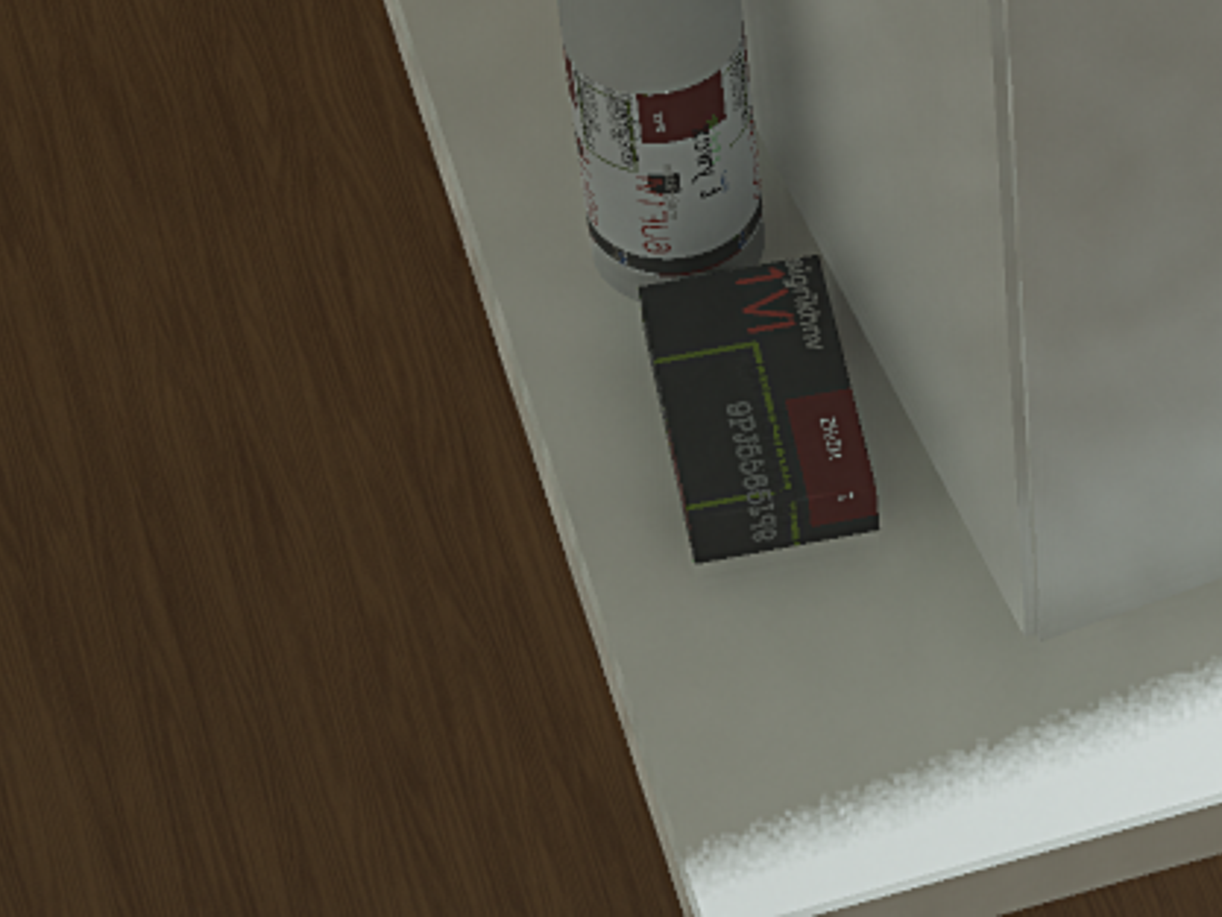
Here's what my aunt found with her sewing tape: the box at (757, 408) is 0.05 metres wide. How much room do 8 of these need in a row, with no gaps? 0.4 metres
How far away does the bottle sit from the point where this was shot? approx. 1.47 metres
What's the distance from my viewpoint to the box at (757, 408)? approx. 1.49 metres
